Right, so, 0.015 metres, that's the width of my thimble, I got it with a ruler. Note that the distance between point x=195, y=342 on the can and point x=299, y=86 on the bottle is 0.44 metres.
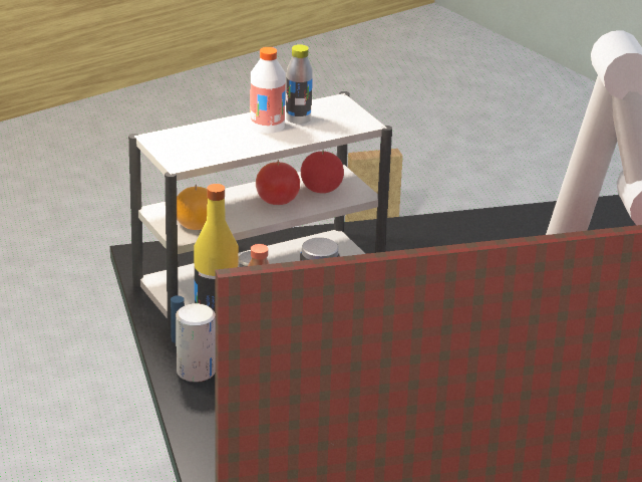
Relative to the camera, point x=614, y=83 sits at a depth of 2.26 metres.
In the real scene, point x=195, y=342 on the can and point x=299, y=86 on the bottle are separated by 0.44 metres, point to point.
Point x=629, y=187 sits 2.29 metres from the camera.
